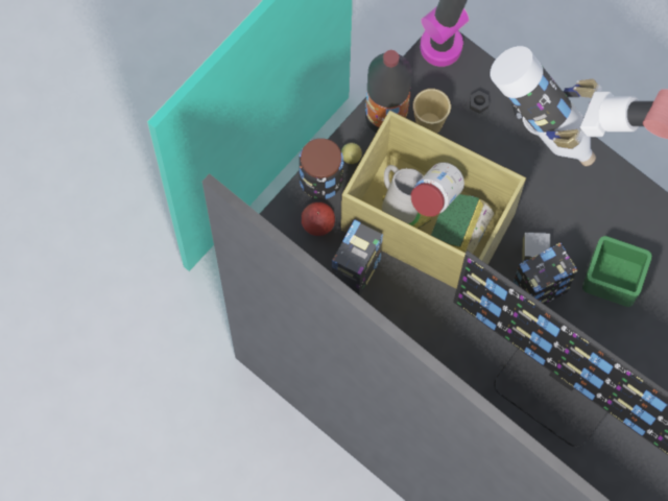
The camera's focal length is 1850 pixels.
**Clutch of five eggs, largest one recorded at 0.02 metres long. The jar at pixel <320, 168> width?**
0.09 metres

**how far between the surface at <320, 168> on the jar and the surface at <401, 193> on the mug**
0.18 metres

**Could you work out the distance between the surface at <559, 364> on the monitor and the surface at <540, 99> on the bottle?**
0.52 metres

